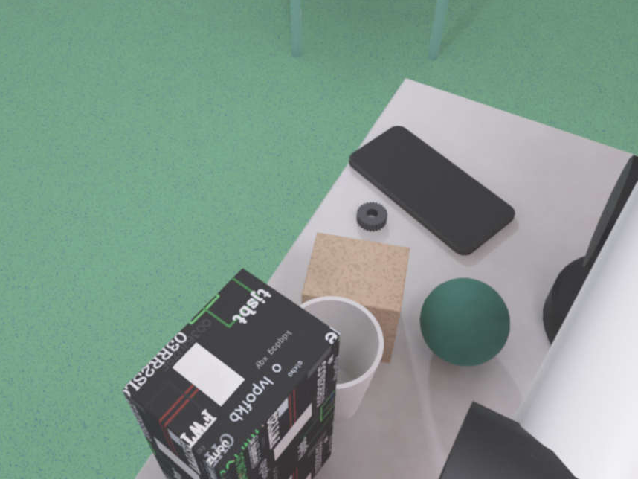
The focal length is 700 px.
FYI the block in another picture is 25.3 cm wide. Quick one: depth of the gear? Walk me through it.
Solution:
Real span ≈ 2.7 cm
Endpoints: (356, 216), (387, 216)
Apparent span = 387 - 356 = 31 px
Depth = focal length × real span / apparent span = 700 × 2.7 / 31 = 61.0 cm
